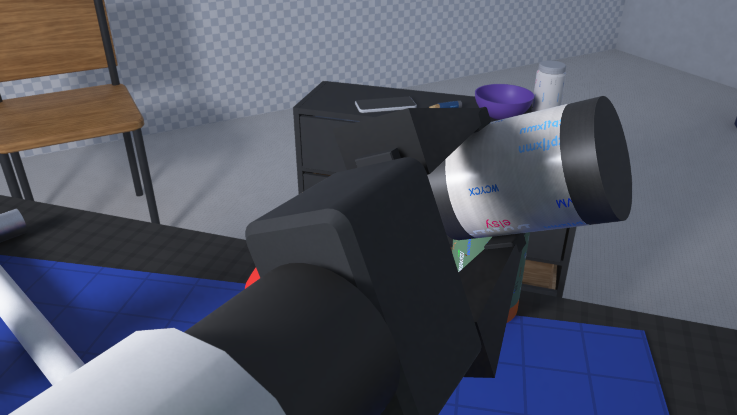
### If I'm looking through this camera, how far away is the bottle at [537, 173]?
27.7 centimeters

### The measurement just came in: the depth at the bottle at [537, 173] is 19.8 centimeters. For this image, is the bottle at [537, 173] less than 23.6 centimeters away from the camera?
yep

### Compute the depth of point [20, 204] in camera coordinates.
49.4 centimeters

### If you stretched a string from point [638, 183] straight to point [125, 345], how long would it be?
192.1 centimeters

